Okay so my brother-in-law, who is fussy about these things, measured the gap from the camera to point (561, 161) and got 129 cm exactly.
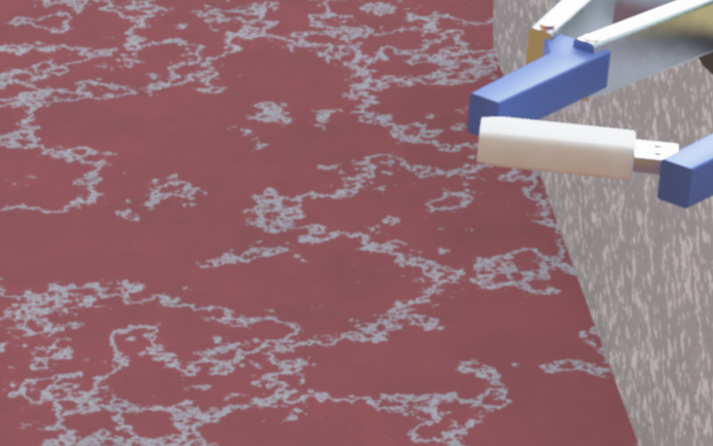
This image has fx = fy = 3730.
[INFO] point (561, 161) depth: 129 cm
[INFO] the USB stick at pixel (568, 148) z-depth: 129 cm
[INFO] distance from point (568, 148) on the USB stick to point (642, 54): 11 cm
